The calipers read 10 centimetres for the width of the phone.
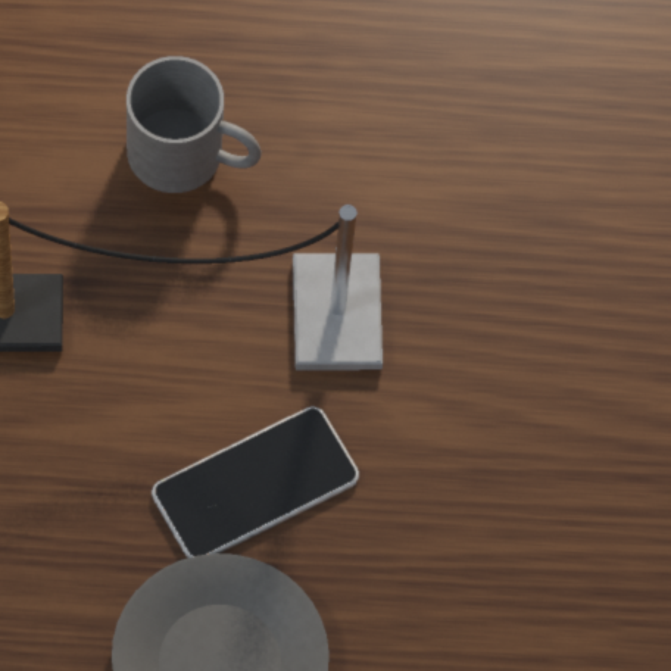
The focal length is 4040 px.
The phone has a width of 10 centimetres.
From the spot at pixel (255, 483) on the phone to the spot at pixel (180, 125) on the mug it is 44 centimetres.
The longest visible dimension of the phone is 21 centimetres.
